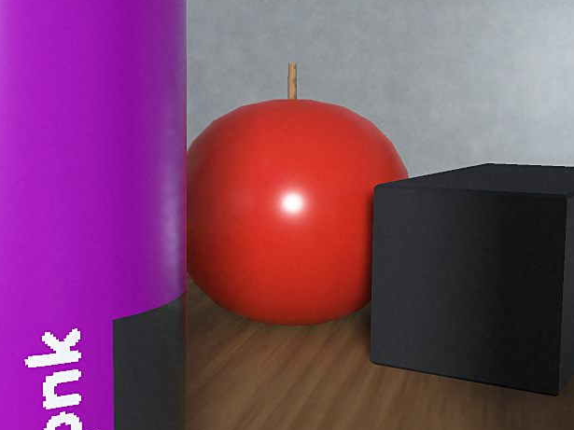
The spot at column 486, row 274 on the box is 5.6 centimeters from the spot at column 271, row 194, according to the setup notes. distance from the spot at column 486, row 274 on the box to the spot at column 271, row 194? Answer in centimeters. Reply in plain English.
Taking depth into account, the spot at column 486, row 274 on the box and the spot at column 271, row 194 are 5.6 centimeters apart.
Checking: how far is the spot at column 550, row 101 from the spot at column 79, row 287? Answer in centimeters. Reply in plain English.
Between the spot at column 550, row 101 and the spot at column 79, row 287, the distance is 298.8 centimeters.
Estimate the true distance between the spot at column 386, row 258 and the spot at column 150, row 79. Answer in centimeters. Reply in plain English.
Measured point to point, the spot at column 386, row 258 and the spot at column 150, row 79 are 11.1 centimeters apart.
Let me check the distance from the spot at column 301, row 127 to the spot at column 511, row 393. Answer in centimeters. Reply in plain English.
The 3D distance between the spot at column 301, row 127 and the spot at column 511, row 393 comes to 8.3 centimeters.
